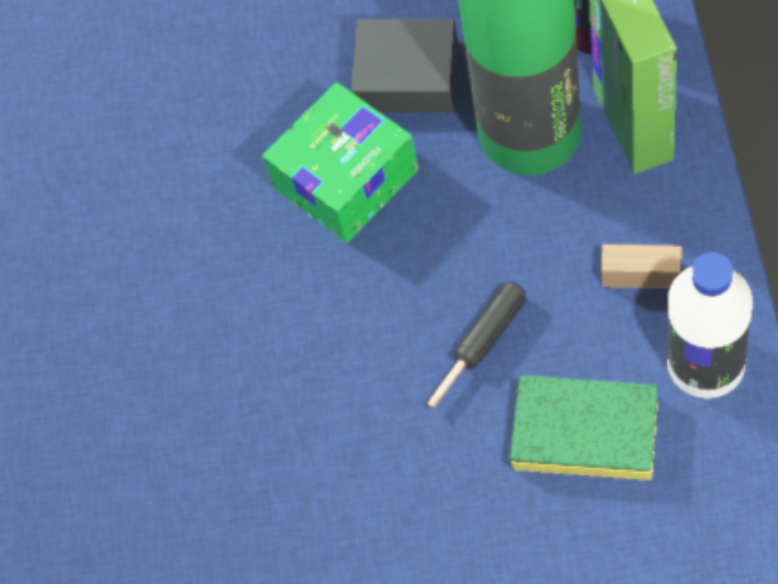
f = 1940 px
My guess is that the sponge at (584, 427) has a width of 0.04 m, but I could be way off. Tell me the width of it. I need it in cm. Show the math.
Distance: about 149.7 cm
Edge pixels: (580, 474), (588, 379)
Span in the image = sqrt((588 - 580)^2 + (474 - 379)^2) = 95 px
Physical span = distance * span in the image / focal length = 149.7 * 95 / 1940 = 7.3 cm
